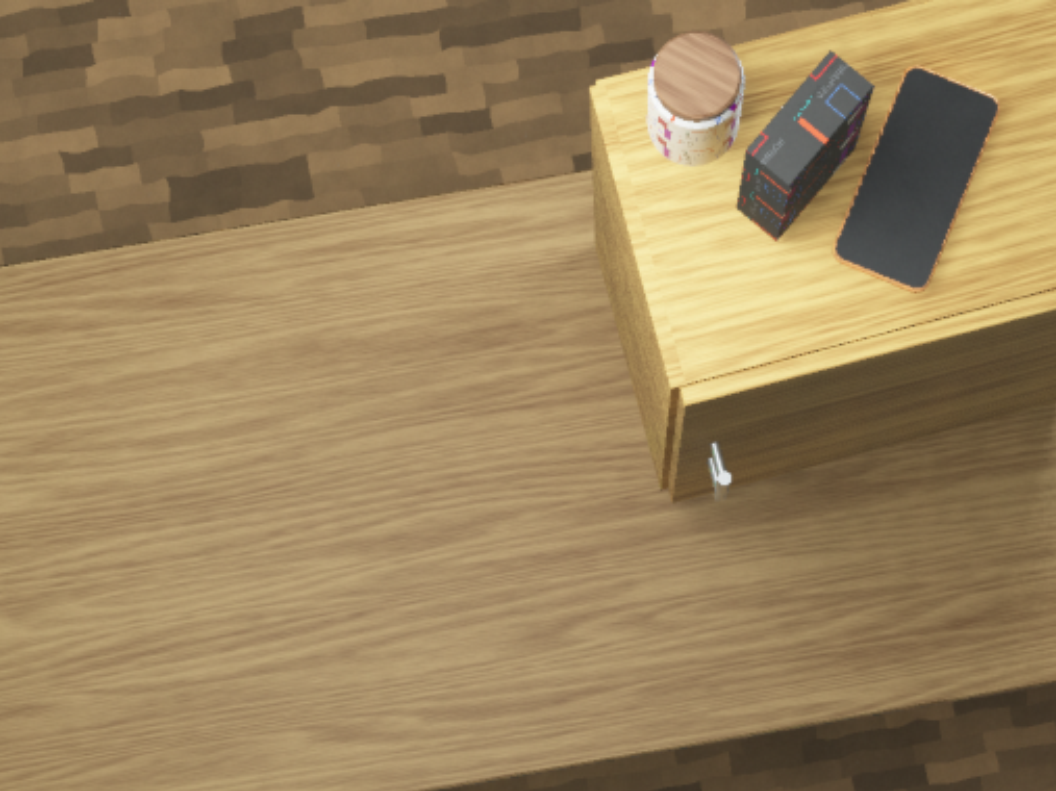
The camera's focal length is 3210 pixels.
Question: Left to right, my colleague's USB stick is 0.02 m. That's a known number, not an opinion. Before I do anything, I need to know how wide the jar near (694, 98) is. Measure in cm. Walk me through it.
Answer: Distance: about 217.6 cm
Edges: (648, 98), (742, 98)
Apparent span = 742 - 648 = 94 px
Physical span = distance * apparent span / focal length = 217.6 * 94 / 3210 = 6.4 cm
